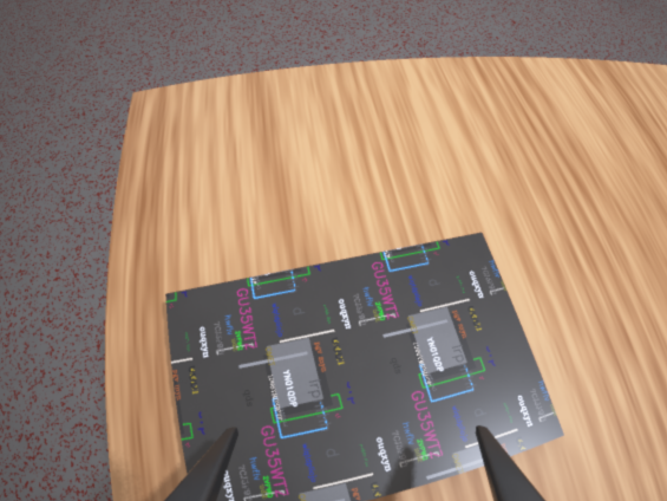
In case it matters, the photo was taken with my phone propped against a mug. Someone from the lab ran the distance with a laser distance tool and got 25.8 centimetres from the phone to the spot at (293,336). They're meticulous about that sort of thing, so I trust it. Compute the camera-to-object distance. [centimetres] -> The camera sees the spot at (293,336) at a depth of 25.8 centimetres.
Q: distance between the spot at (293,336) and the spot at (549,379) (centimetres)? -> As the crow flies, the spot at (293,336) to the spot at (549,379) is 15.4 centimetres.
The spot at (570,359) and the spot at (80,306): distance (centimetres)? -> The vector from the spot at (570,359) to the spot at (80,306) has a length of 148.2 centimetres.
